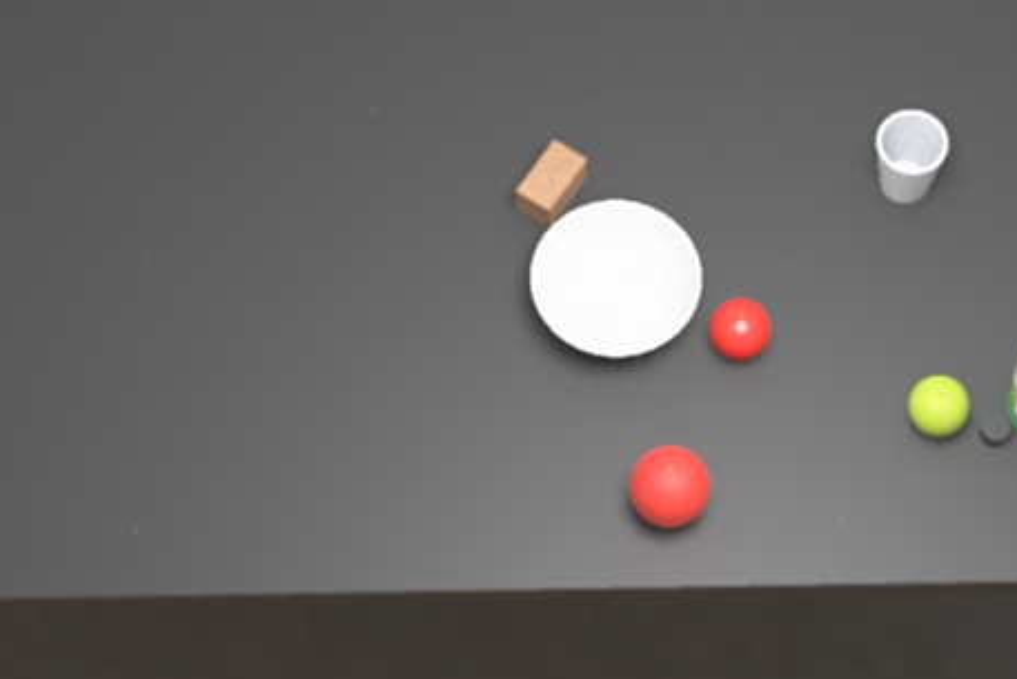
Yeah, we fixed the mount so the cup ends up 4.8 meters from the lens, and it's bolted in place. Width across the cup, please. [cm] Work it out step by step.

Depth = 480.0 cm (from the question)
Edges: (880, 156), (942, 156)
Size in the image = 942 - 880 = 62 px
Focal length ~ 3570 px
True size = depth * size in the image / focal length = 480.0 * 62 / 3570 = 8.3 cm
